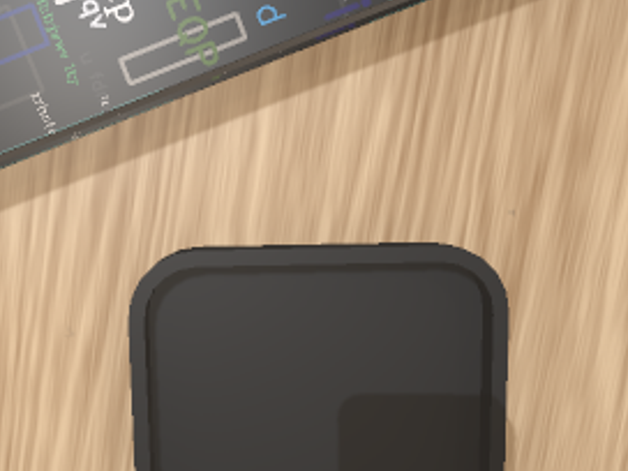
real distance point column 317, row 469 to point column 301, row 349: 0.032 m
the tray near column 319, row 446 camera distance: 0.2 m
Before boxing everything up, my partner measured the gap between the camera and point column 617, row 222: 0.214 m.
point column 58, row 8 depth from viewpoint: 0.173 m
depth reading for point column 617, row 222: 0.214 m
